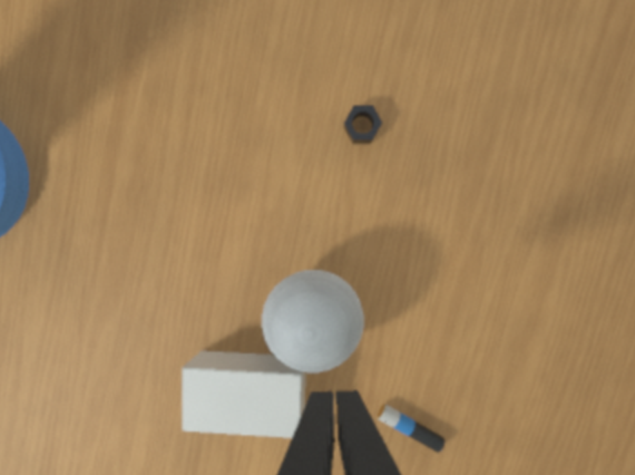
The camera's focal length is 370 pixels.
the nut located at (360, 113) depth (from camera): 0.223 meters
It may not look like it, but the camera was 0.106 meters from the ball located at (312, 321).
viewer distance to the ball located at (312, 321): 0.106 meters
